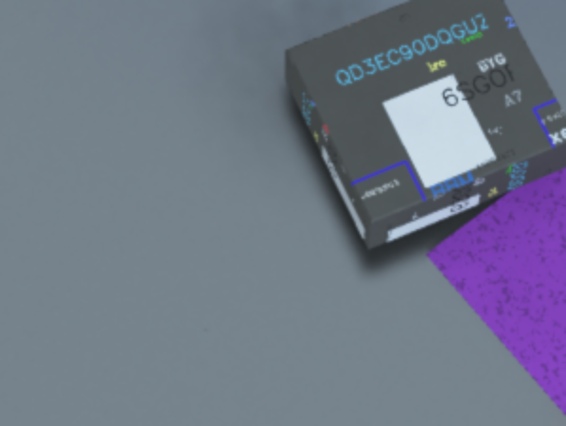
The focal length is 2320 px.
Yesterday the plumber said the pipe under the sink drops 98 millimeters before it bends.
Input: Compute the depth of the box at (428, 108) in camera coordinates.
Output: roughly 840 millimeters
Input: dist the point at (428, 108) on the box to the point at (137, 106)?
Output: roughly 112 millimeters
